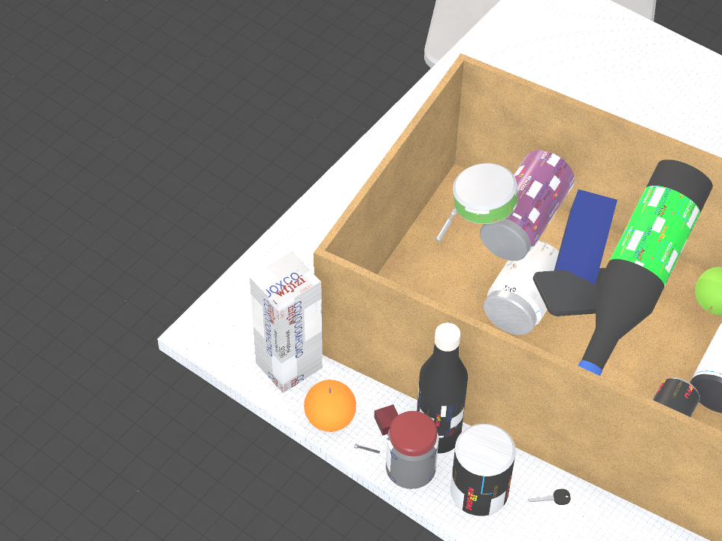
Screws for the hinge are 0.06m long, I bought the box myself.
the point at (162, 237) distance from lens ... 3.48m
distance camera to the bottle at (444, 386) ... 1.97m
